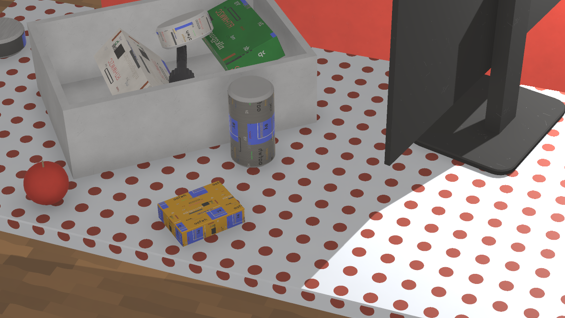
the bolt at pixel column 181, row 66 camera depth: 174 centimetres
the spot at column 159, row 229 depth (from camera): 157 centimetres
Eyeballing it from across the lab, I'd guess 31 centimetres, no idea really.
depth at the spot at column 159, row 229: 157 centimetres
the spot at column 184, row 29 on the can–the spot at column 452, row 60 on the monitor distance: 43 centimetres
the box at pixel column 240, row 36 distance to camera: 176 centimetres
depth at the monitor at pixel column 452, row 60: 154 centimetres
